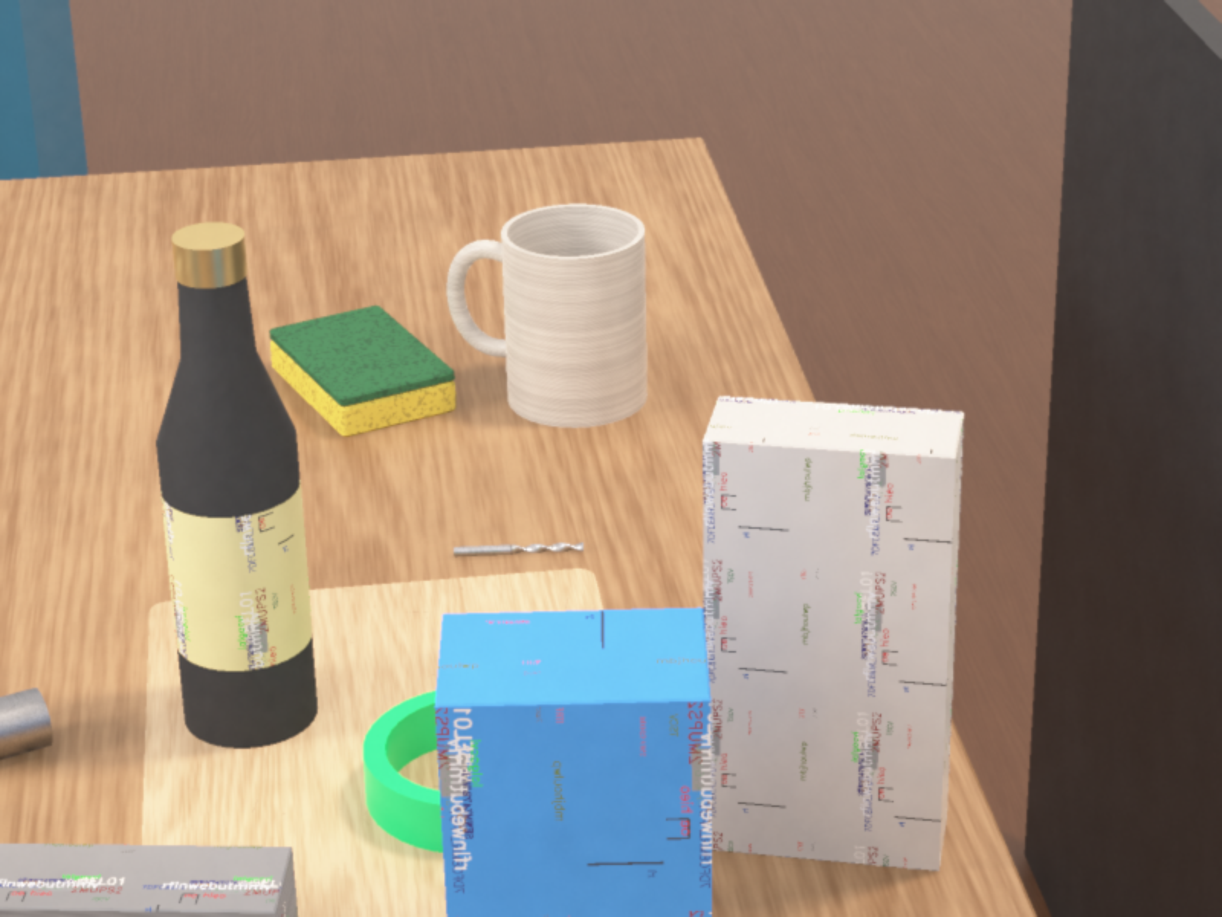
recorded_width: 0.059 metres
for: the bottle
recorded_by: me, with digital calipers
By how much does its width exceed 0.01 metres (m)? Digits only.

0.049

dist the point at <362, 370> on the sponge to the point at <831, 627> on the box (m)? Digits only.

0.49

